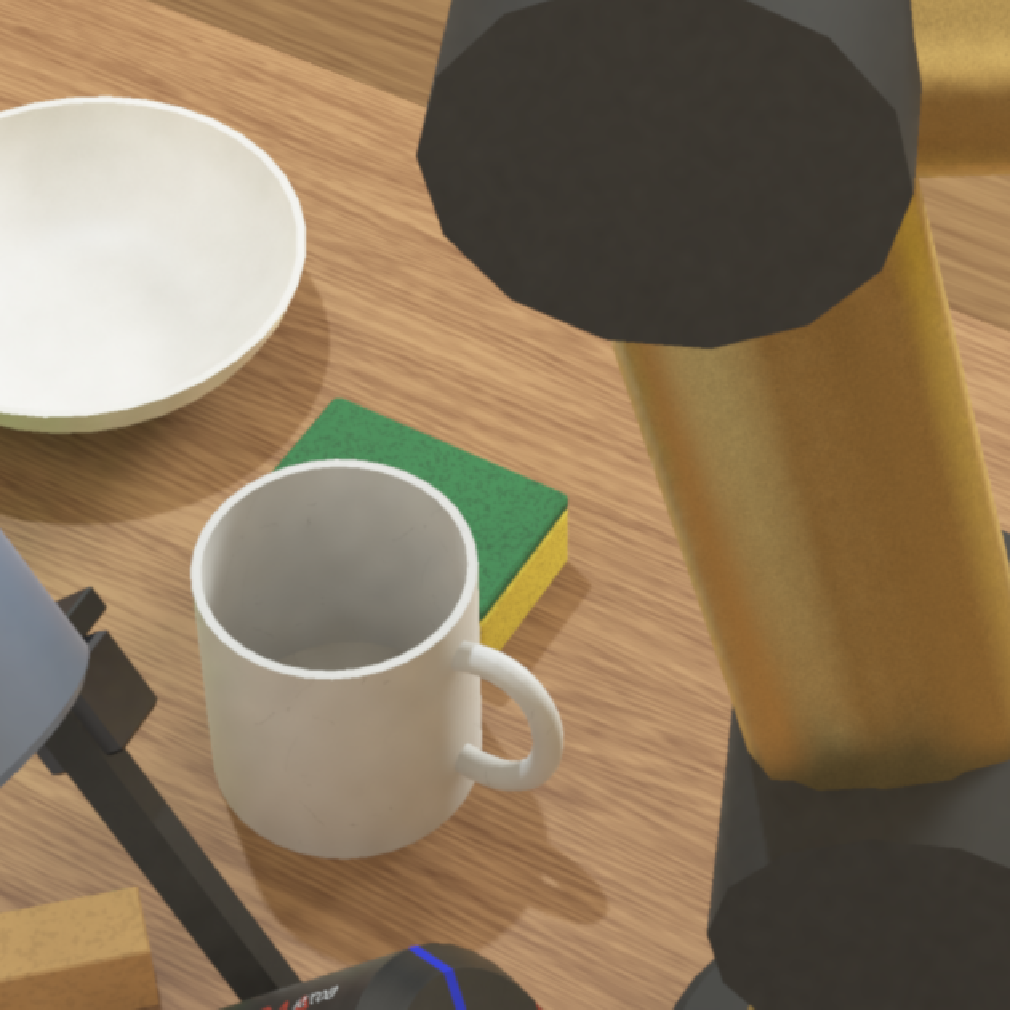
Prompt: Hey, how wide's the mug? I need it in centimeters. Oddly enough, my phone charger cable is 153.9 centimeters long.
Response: 10

